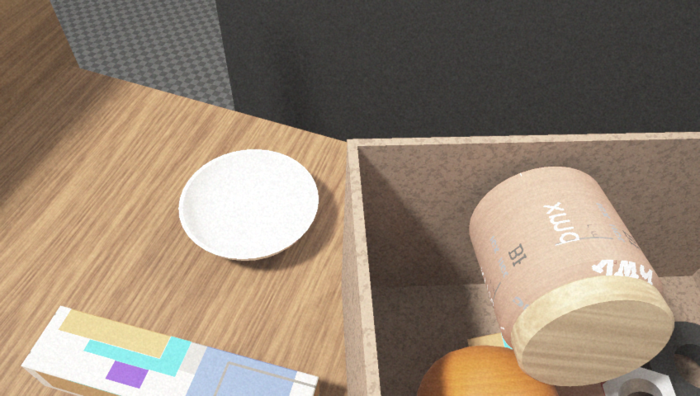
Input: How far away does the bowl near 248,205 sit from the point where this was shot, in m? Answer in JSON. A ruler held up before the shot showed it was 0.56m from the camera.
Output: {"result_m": 0.56}
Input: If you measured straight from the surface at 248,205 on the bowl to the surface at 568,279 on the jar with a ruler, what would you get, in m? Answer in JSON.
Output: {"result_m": 0.34}
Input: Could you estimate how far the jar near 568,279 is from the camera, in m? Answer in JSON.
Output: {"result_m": 0.3}
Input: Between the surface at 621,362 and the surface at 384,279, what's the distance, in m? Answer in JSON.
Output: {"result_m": 0.21}
